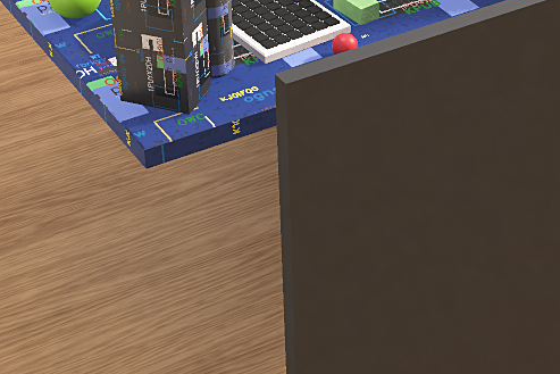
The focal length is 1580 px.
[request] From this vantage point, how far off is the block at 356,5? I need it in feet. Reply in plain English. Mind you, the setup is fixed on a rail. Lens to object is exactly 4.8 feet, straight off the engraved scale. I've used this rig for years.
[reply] The z-distance from the camera to the block at 356,5 is 4.8 feet.
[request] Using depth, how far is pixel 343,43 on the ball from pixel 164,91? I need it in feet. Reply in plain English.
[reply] The Euclidean distance from pixel 343,43 on the ball to pixel 164,91 measures 0.6 feet.
